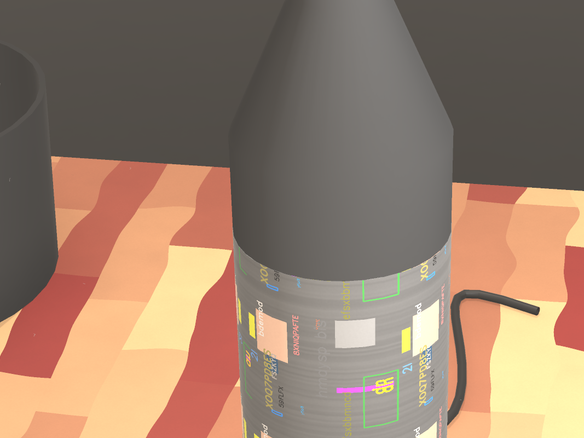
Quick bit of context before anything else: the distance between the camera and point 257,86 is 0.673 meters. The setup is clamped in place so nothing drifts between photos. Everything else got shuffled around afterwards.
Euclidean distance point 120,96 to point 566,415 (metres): 2.325
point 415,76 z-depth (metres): 0.667
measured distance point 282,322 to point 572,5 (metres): 2.868
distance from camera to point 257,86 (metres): 0.673
